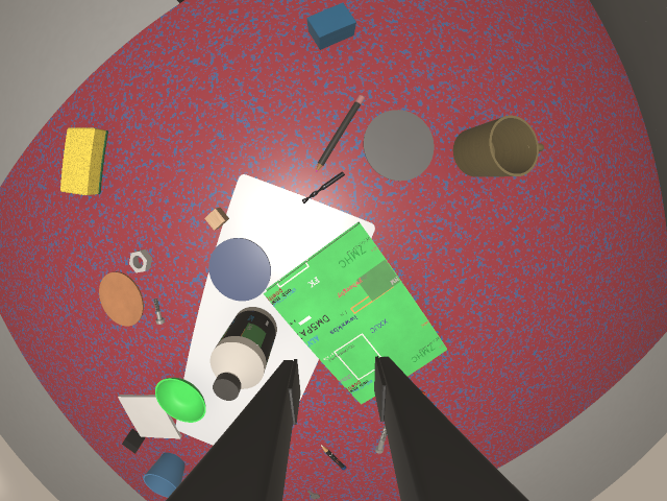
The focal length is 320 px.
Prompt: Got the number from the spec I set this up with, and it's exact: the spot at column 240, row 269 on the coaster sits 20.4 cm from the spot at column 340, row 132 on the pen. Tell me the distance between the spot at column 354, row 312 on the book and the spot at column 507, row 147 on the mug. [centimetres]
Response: 27.3

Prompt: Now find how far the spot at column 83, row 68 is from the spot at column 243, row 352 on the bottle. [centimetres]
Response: 162.5

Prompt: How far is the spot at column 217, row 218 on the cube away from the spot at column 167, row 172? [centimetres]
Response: 9.8

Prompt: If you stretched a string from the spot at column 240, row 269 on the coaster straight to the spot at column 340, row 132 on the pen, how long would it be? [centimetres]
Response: 20.4

